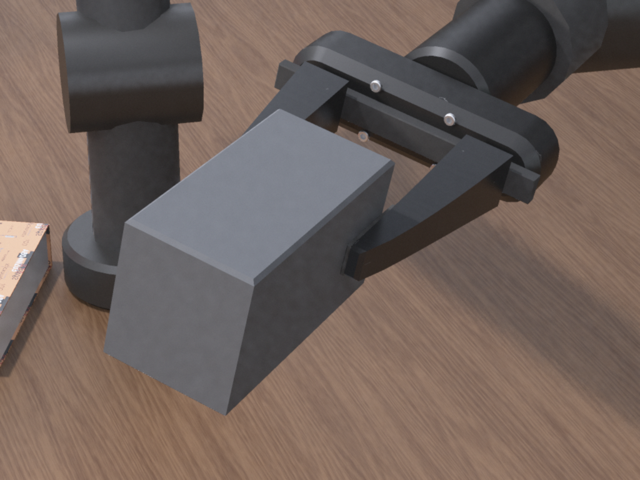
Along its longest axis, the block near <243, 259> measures 11.7cm.
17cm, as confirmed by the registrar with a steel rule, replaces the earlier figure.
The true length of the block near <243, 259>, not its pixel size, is 17cm.
